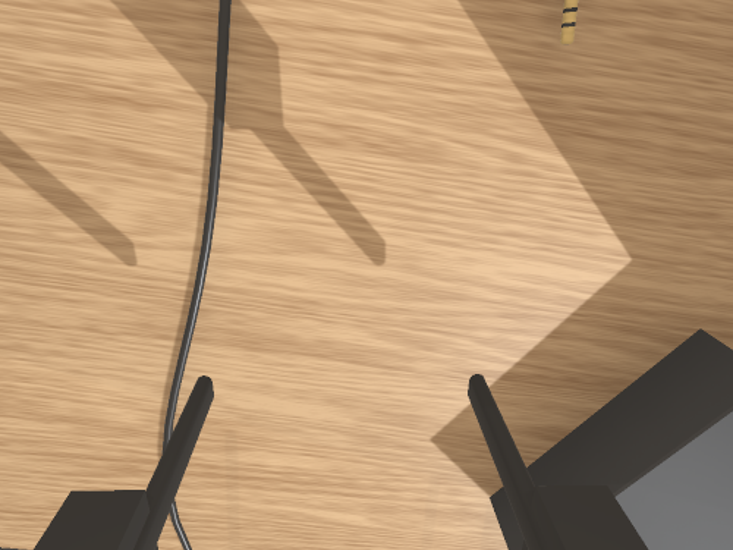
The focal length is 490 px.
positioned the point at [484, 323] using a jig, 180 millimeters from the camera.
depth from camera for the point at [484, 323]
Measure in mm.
180 millimeters

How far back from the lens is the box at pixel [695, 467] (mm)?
About 164 millimeters

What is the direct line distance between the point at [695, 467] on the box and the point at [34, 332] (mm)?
About 232 millimeters

